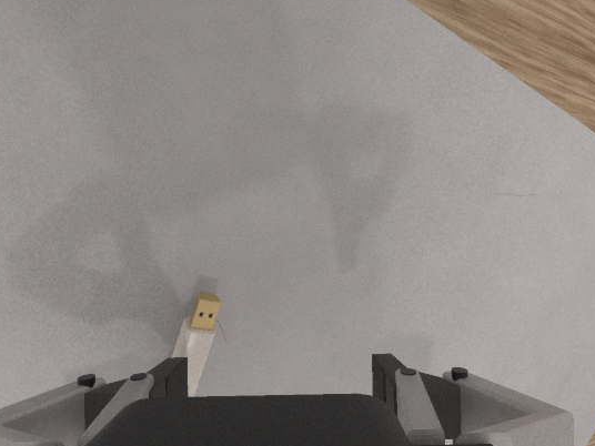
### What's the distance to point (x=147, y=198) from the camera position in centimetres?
12.5 cm.

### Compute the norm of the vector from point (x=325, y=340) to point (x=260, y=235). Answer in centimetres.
6.4 cm.

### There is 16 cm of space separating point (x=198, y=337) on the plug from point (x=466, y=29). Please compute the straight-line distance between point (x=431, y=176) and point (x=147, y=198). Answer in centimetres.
11.8 cm.

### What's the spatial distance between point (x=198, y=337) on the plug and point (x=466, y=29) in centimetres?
16 cm.

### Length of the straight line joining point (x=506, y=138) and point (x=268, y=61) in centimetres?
12 cm.

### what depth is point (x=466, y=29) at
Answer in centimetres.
14.8 cm.

